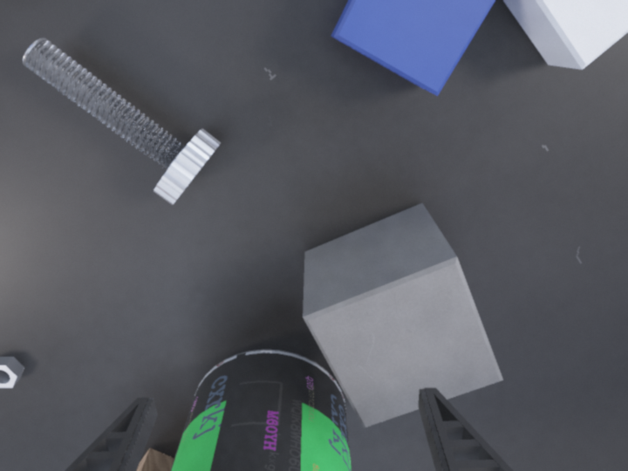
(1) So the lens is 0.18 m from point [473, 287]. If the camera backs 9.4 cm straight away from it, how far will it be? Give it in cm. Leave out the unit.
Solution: 27.4
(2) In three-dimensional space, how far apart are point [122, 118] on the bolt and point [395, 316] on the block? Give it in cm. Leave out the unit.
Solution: 9.7
